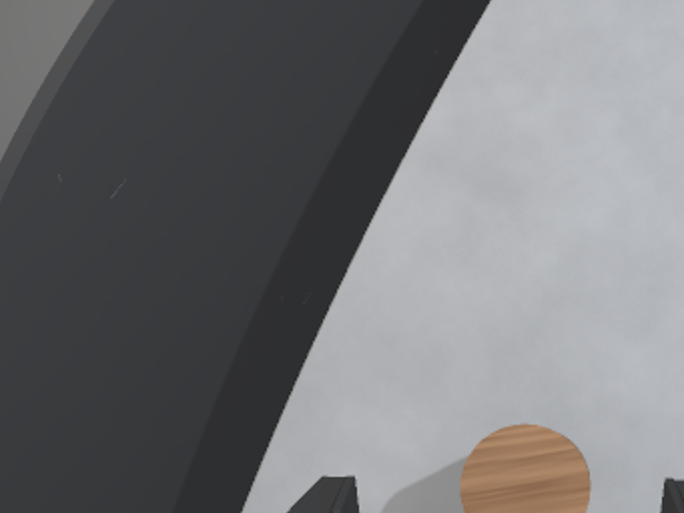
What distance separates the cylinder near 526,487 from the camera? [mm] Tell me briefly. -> Estimated at 255 mm.
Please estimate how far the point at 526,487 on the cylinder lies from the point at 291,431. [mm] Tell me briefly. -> Just about 147 mm.
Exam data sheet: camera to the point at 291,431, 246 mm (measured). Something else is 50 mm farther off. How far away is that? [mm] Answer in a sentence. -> Going by the figure you gave, it's 296 mm.
